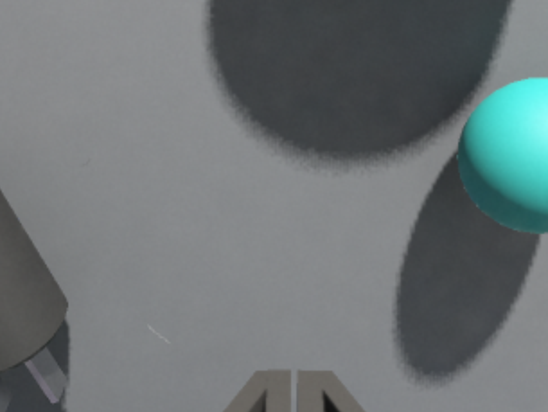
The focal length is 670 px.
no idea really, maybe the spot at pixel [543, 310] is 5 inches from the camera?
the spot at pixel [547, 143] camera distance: 4 inches
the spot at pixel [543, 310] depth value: 6 inches
